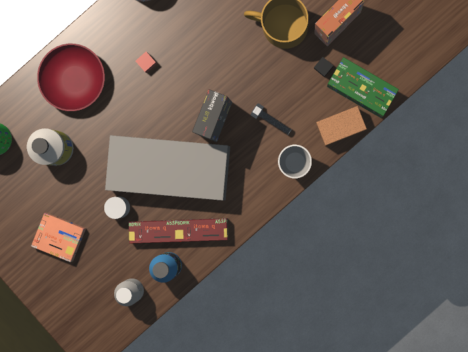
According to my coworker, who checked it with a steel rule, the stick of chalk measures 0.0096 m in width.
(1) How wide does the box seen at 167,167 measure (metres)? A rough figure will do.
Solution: 0.1
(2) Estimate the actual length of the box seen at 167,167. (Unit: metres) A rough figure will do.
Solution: 0.2
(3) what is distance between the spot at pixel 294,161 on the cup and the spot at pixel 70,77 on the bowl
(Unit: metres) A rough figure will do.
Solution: 0.5
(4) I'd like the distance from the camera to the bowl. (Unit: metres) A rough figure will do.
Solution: 2.5
